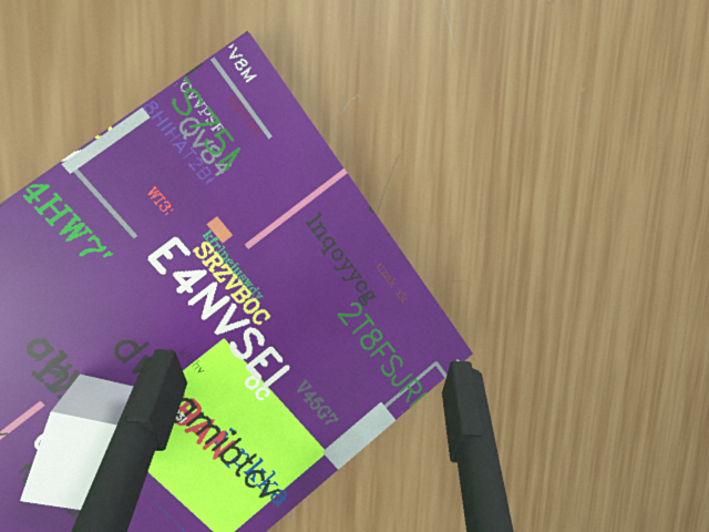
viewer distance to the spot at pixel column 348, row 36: 7 inches
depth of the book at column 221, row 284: 6.5 inches
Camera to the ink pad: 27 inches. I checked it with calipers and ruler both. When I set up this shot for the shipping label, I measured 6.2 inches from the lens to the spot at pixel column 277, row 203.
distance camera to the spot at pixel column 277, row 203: 6.2 inches
